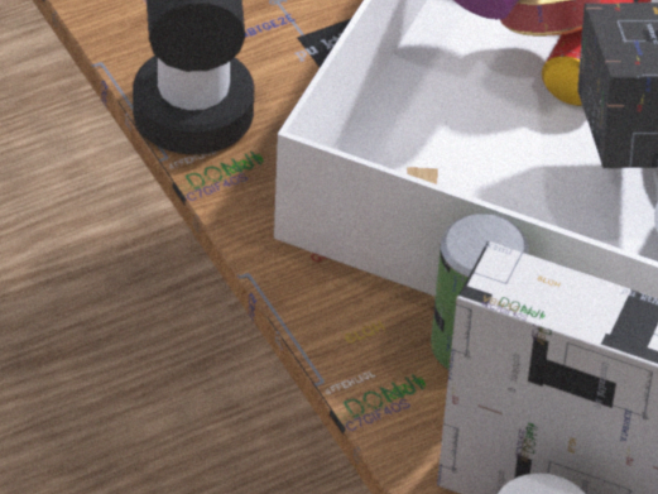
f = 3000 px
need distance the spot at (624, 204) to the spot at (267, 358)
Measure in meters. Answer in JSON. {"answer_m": 0.97}
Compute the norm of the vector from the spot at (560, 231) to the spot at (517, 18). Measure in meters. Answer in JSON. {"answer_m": 0.28}
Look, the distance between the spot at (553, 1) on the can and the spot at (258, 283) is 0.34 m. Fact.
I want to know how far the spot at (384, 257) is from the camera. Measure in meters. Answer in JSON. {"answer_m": 2.35}
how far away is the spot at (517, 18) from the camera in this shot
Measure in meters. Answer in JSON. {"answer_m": 2.46}
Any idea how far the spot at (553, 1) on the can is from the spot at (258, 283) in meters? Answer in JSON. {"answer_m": 0.34}
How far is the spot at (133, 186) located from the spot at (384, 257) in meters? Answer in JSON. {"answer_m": 1.18}
